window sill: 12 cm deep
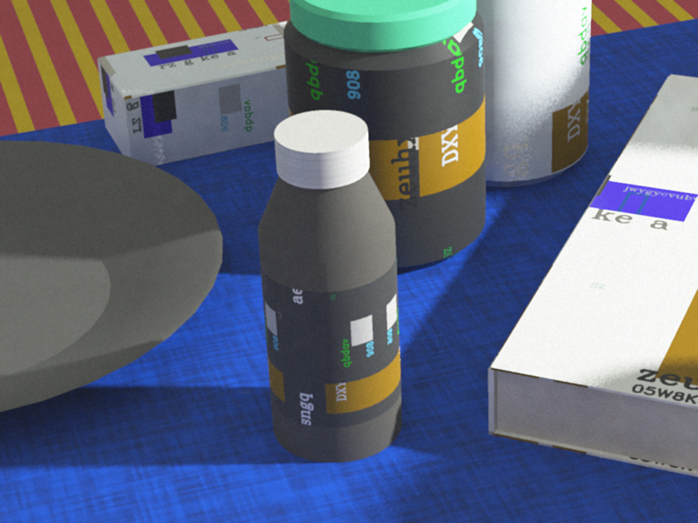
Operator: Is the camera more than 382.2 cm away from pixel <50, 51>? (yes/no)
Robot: No.
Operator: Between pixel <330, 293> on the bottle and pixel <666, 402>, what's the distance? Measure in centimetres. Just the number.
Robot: 11.6
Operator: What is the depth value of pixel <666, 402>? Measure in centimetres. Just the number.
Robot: 63.1
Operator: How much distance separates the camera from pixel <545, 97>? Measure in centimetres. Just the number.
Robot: 79.5
